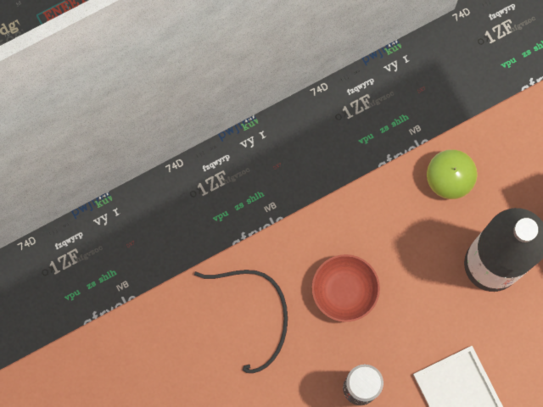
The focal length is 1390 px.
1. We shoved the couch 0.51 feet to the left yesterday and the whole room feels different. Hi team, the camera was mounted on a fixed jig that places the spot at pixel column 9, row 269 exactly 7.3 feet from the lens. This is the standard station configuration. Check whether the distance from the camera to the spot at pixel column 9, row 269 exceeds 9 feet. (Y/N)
N
